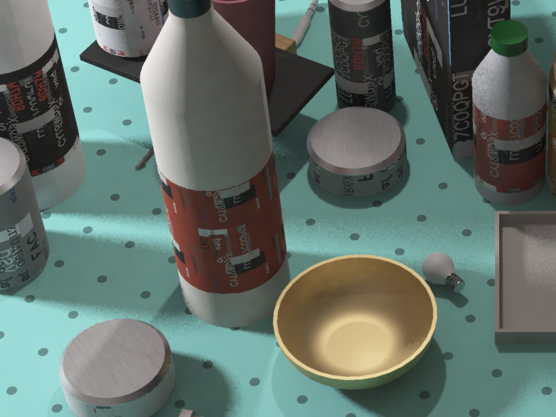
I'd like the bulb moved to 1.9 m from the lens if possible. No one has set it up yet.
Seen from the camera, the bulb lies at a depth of 1.4 m.
